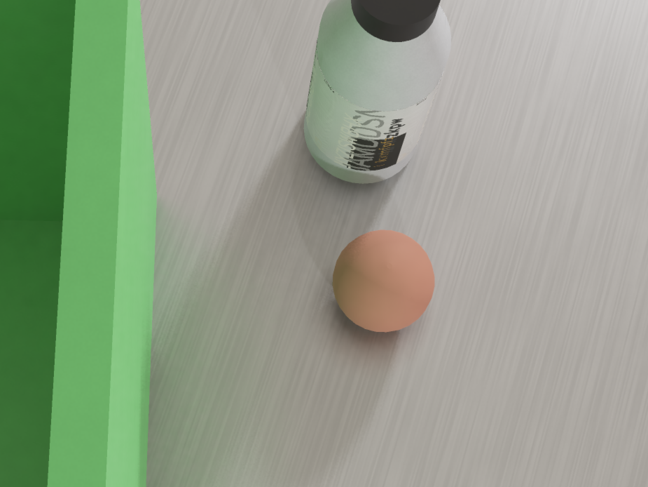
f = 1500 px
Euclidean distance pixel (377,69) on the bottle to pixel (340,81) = 1.8cm
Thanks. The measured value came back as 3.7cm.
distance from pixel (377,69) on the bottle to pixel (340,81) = 3.7cm
